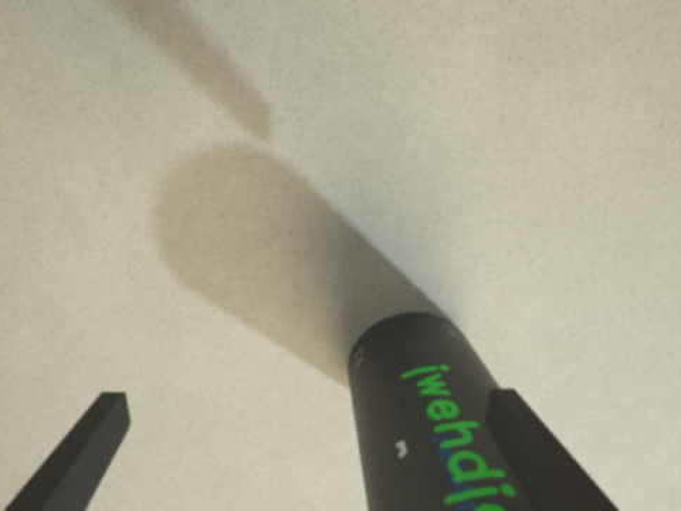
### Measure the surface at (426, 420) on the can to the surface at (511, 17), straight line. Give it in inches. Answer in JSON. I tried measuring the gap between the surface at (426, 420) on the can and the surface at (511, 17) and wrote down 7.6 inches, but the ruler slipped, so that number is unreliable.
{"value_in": 6.3}

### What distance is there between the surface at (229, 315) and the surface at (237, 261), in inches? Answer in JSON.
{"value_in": 1.2}

